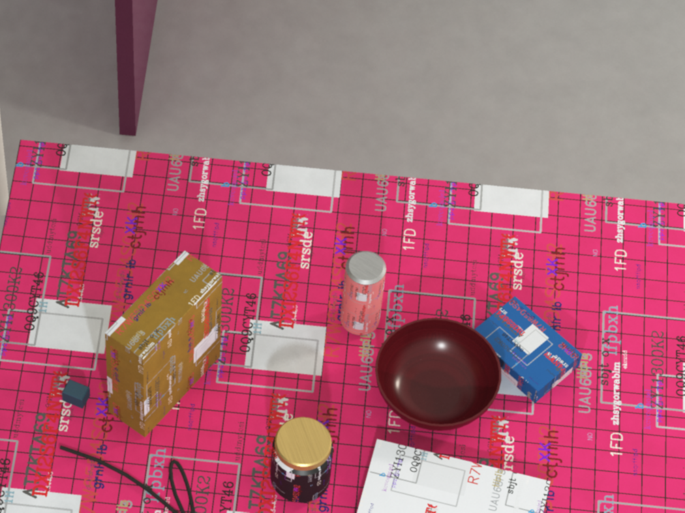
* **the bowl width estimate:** 0.16 m
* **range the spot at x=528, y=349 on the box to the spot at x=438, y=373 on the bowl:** 0.12 m
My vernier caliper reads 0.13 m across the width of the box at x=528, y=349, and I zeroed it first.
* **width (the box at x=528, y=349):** 0.13 m
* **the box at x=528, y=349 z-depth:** 3.24 m
